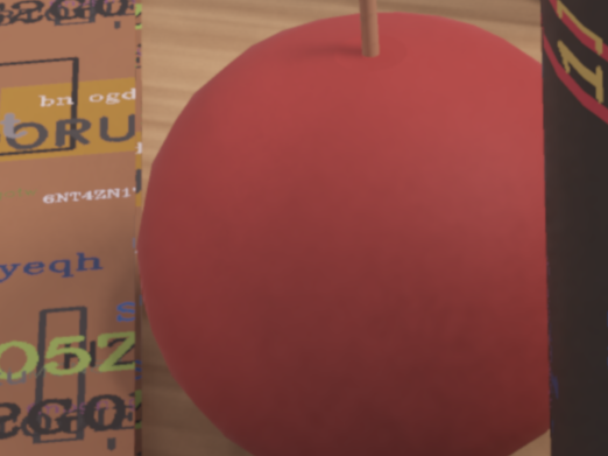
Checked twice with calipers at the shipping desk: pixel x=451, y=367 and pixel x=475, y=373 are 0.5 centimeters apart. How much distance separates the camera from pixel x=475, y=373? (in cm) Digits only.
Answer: 50.9
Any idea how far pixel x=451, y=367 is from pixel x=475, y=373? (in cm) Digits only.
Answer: 0.5
